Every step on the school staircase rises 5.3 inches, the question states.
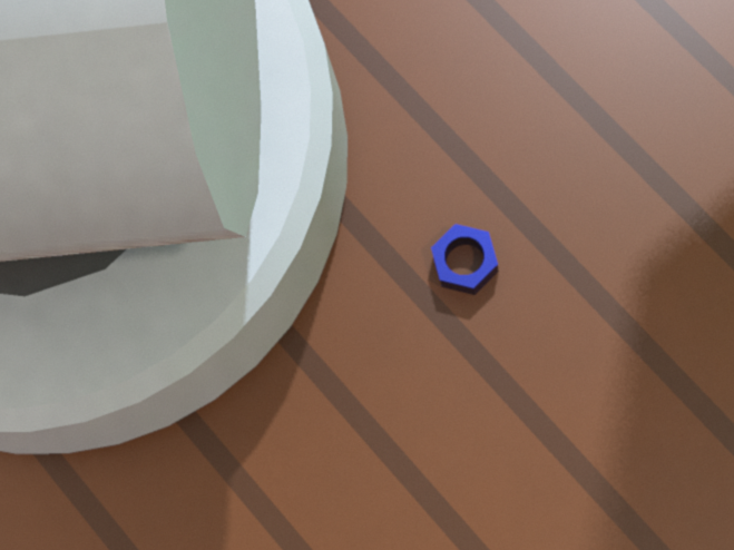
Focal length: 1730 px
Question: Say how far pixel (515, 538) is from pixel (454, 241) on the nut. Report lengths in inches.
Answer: Taking depth into account, pixel (454, 241) on the nut and pixel (515, 538) are 2.5 inches apart.

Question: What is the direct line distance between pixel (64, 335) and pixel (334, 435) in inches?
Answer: The vector from pixel (64, 335) to pixel (334, 435) has a length of 2.5 inches.

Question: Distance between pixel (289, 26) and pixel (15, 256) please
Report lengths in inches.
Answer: The straight-line distance between pixel (289, 26) and pixel (15, 256) is 3.6 inches.

